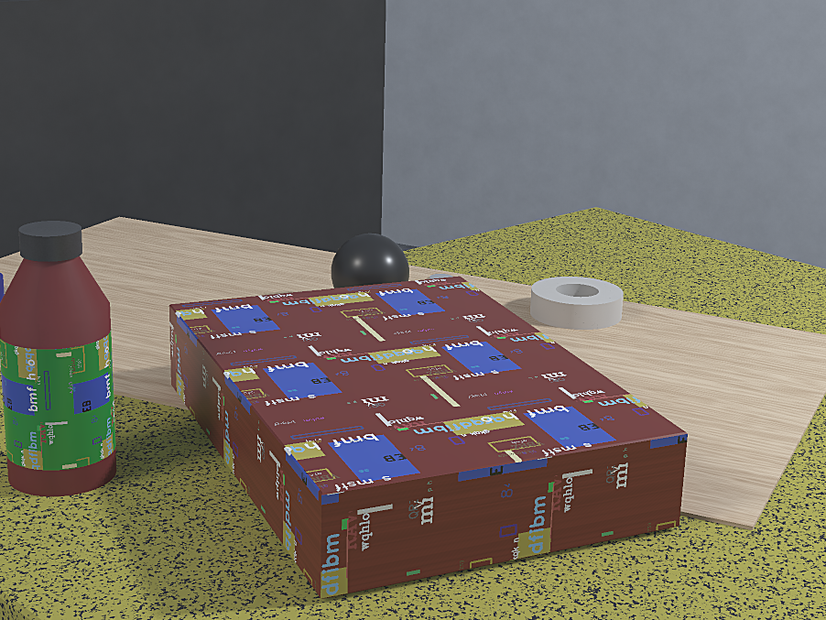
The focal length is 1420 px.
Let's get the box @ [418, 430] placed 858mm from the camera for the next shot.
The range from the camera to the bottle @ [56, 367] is 713mm.
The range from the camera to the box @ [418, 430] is 703mm.
